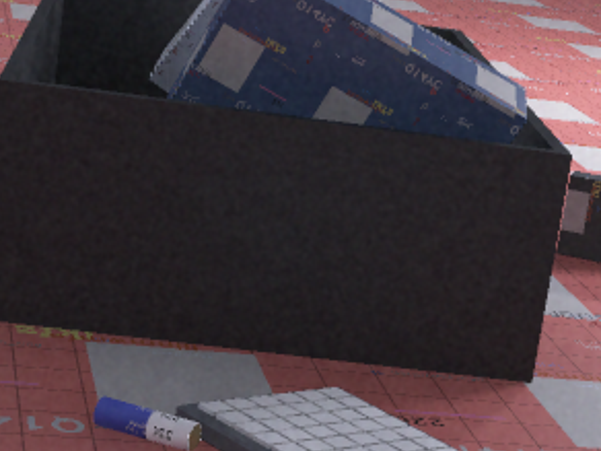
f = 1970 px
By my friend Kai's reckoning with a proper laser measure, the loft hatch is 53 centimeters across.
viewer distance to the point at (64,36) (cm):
194
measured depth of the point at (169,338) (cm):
140
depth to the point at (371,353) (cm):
141
